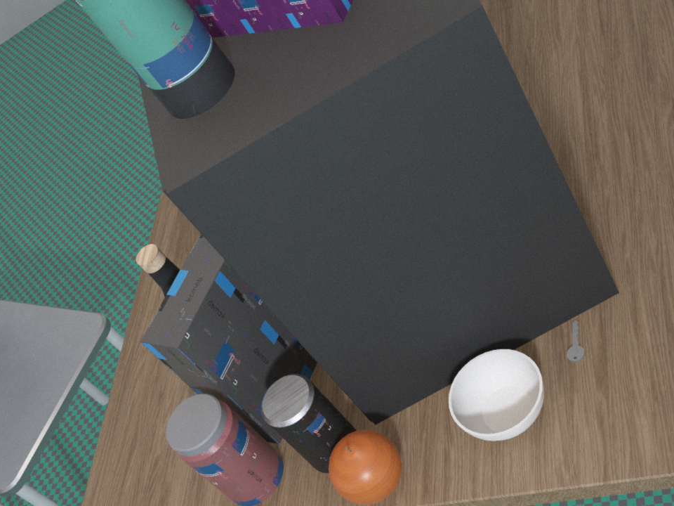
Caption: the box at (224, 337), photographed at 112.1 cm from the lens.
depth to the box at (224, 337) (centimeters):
112.1
